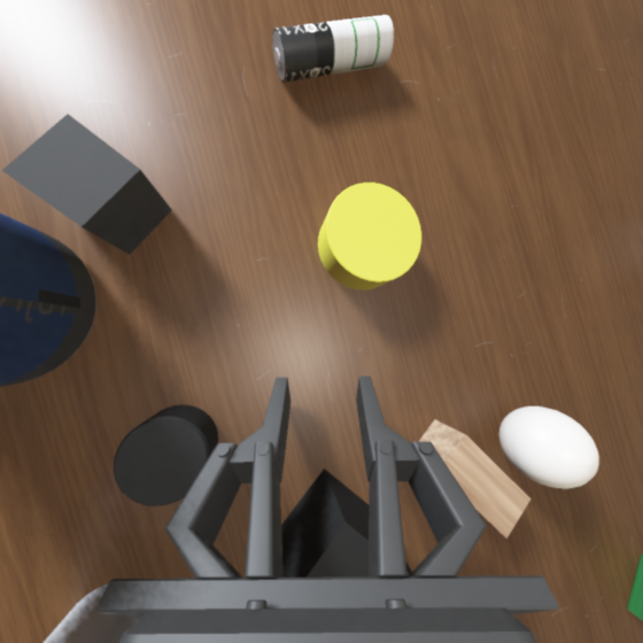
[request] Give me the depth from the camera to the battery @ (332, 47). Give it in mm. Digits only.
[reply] 137
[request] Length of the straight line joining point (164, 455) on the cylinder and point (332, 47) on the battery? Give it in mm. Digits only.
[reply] 227
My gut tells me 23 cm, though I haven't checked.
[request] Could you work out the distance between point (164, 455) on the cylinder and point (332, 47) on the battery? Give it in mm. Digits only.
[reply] 227
